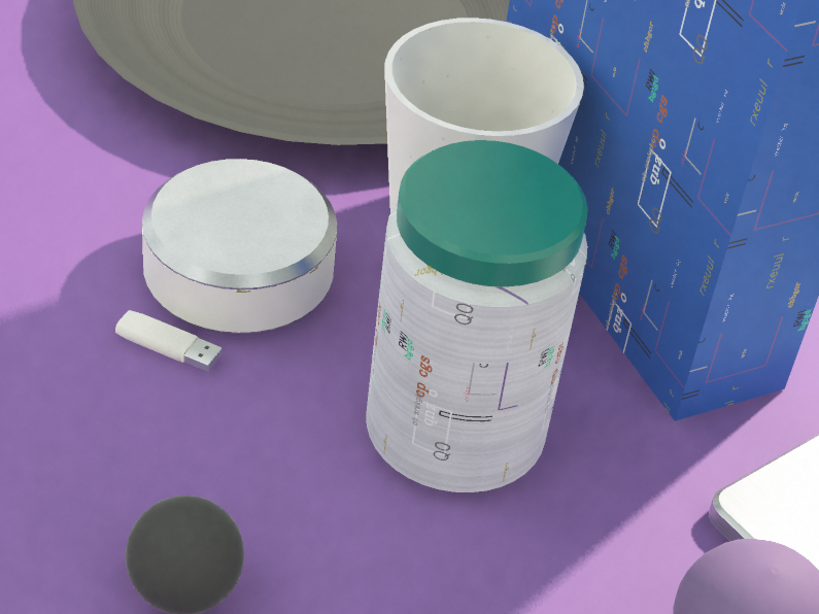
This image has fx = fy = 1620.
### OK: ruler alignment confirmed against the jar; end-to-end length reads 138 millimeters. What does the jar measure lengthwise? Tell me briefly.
138 millimeters end to end.

